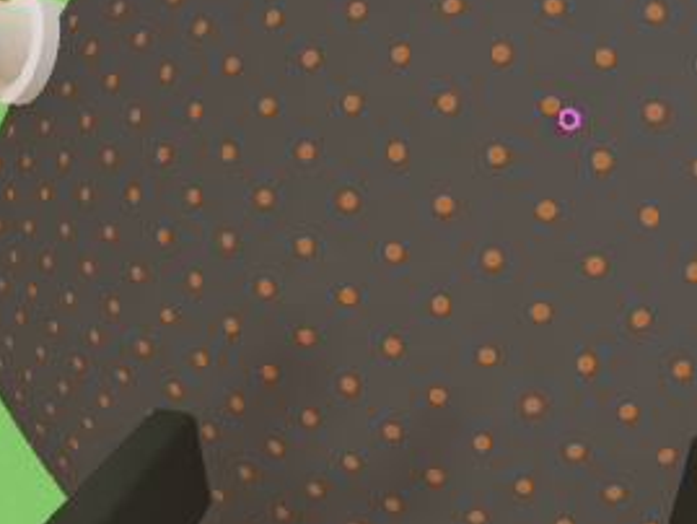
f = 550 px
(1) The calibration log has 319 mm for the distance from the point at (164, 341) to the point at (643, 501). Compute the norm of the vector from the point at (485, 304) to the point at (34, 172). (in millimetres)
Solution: 359 mm
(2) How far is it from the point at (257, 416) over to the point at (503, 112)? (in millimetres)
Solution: 235 mm
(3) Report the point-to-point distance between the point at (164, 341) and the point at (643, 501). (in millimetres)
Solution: 319 mm
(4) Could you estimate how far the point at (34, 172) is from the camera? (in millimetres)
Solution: 391 mm
